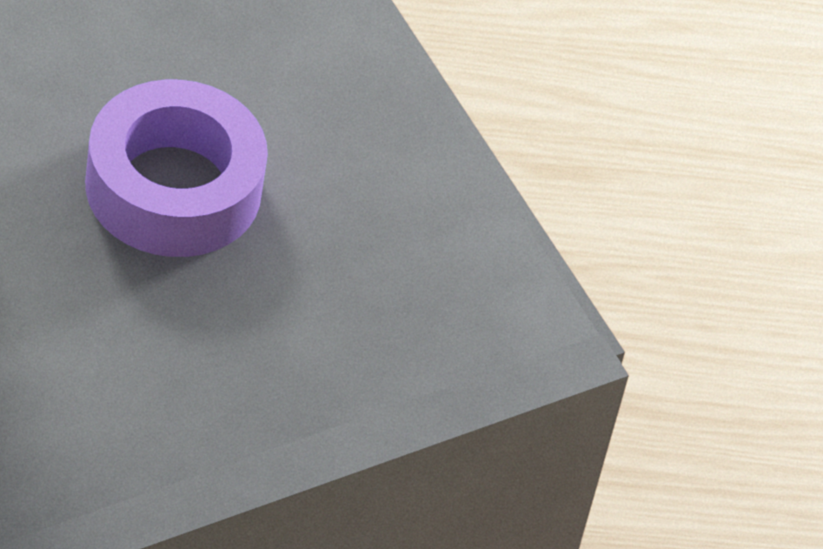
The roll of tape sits 114.7 centimeters from the camera.
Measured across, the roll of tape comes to 5.2 centimeters.
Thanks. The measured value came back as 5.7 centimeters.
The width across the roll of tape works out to 5.7 centimeters.
